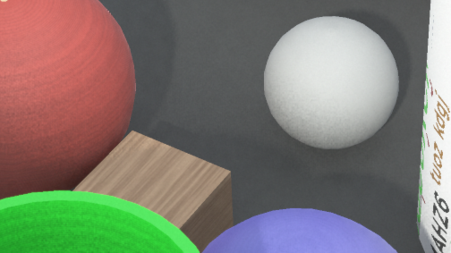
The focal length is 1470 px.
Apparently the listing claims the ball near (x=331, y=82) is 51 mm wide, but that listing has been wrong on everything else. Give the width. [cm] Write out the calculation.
Distance: about 46.5 cm
Opposite edges: (264, 82), (398, 82)
Size in the image = 398 - 264 = 134 px
True size = distance * size in the image / focal length = 46.5 * 134 / 1470 = 4.2 cm
